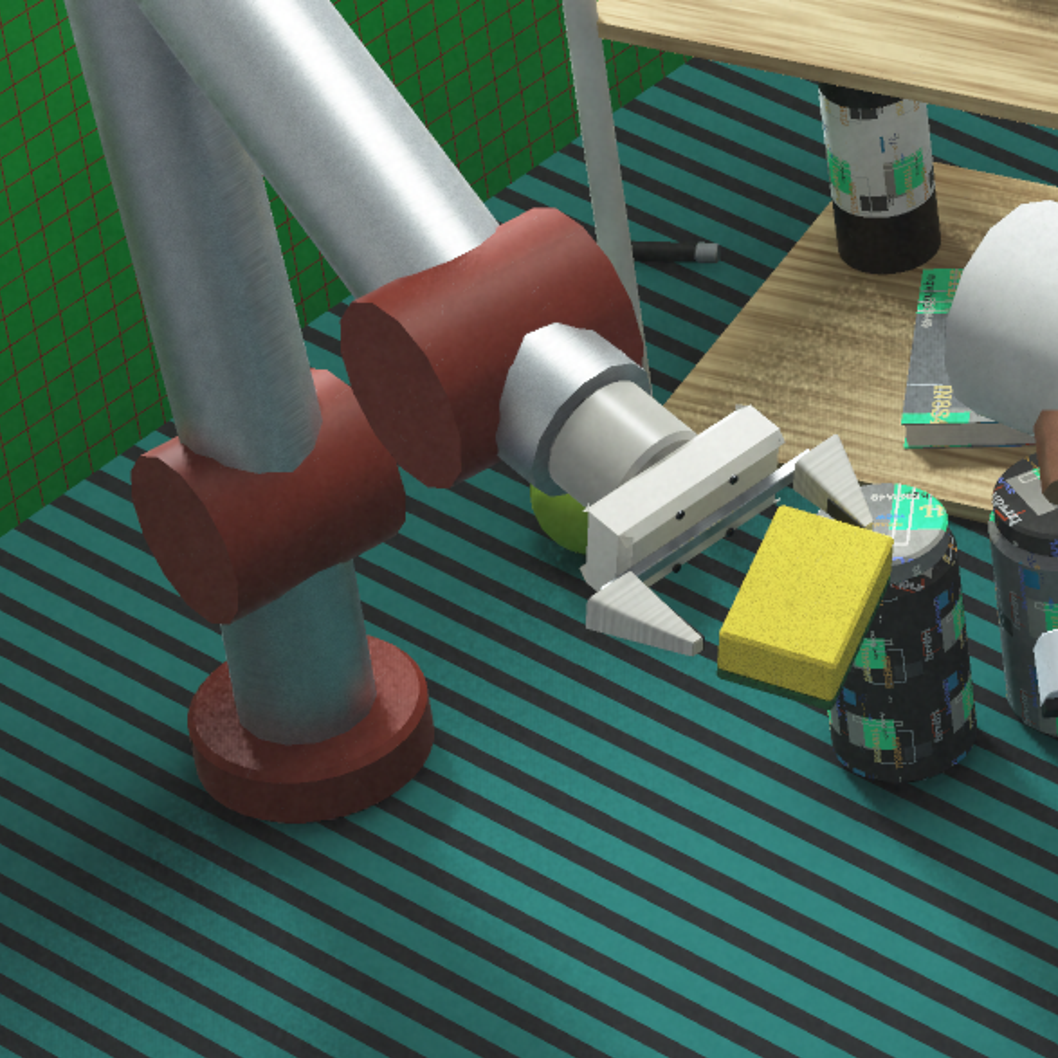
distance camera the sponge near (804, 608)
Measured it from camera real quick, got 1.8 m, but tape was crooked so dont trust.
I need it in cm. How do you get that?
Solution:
True span: about 6.1 cm
Opposite edges: (745, 580), (866, 635)
Span in the image = sqrt((866 - 745)^2 + (635 - 580)^2) = 133 px
Focal length: about 7260 px
Depth = focal length * true span / span in the image = 7260 * 6.1 / 133 = 333.0 cm
